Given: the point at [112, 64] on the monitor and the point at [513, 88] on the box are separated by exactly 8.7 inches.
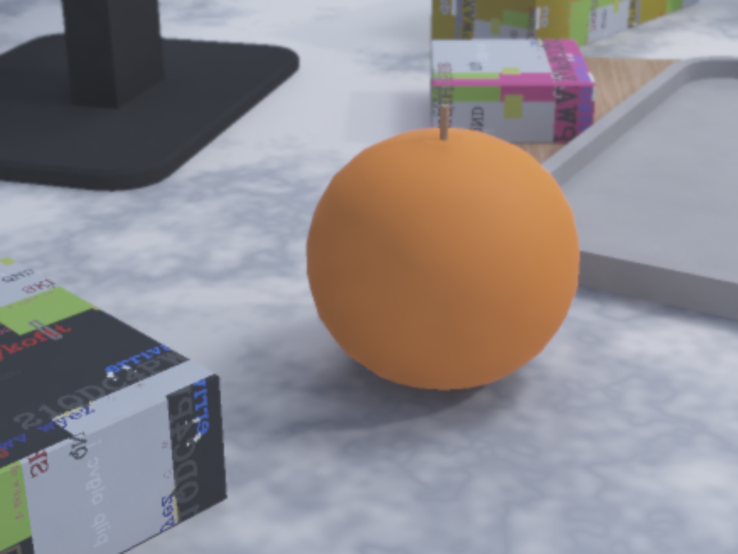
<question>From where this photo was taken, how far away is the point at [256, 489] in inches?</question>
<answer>15.2</answer>
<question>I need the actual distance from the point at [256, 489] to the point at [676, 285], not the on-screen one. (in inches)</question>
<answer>7.8</answer>
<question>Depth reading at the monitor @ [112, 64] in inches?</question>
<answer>27.2</answer>
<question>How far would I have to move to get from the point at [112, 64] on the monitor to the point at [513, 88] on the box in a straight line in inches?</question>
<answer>8.7</answer>
